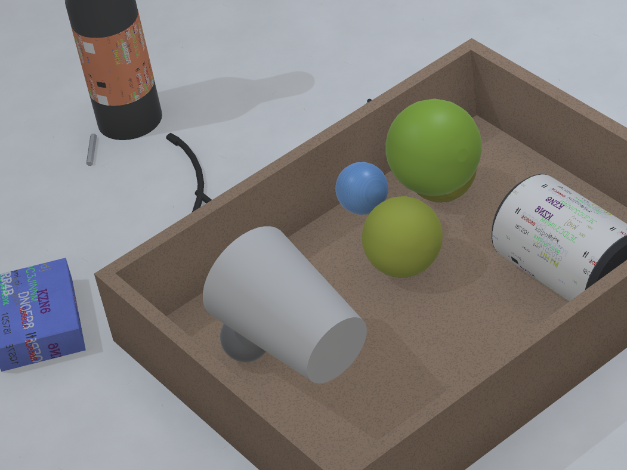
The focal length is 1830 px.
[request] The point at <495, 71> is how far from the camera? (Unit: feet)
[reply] 5.1
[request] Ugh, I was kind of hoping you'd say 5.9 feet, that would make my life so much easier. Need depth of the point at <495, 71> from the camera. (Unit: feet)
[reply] 5.1
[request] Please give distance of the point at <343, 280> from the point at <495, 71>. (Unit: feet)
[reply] 0.8
